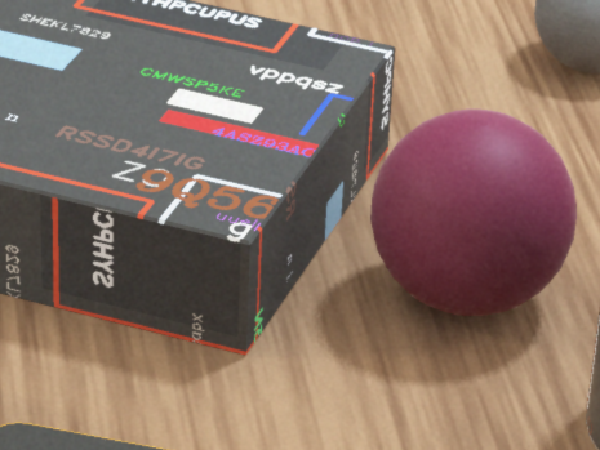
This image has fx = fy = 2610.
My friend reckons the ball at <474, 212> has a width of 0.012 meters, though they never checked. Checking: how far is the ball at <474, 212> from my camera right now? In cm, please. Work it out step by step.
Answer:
Real span ≈ 5.6 cm
Opposite edges: (370, 212), (576, 212)
Span in the image = 576 - 370 = 206 px
Depth = focal length * real span / span in the image = 2610 * 5.6 / 206 = 71.0 cm
